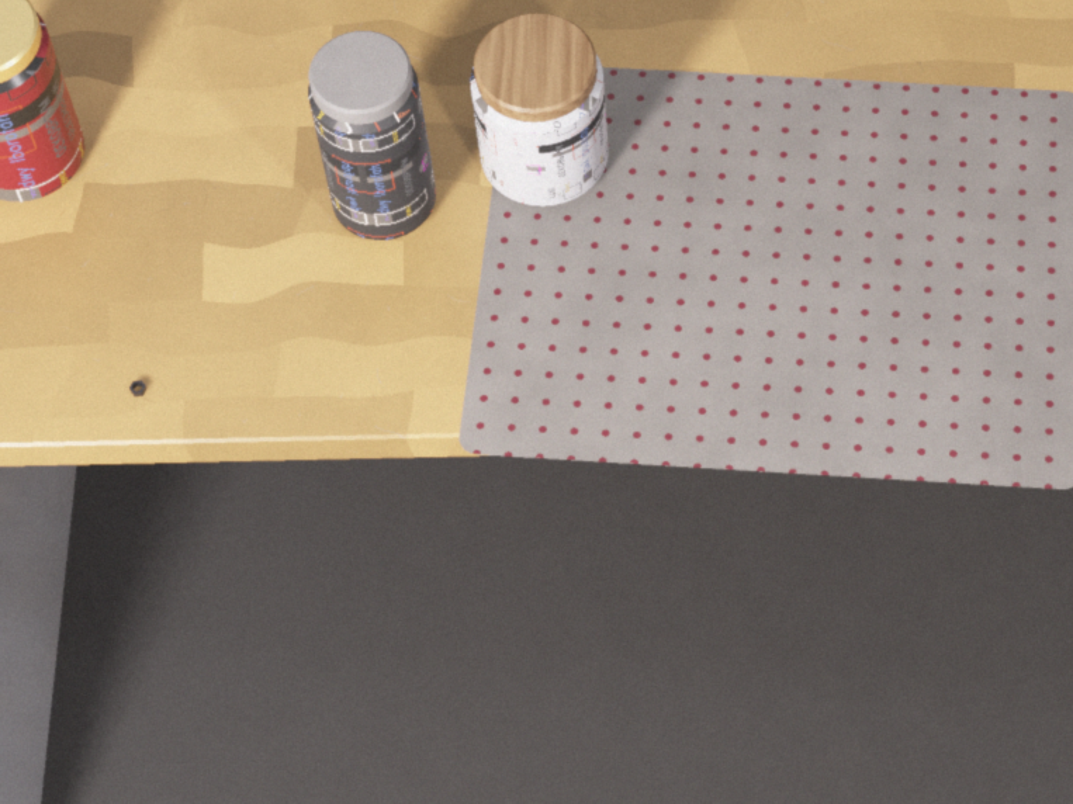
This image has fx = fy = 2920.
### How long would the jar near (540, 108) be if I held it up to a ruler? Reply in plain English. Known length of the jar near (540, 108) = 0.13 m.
0.13 m.

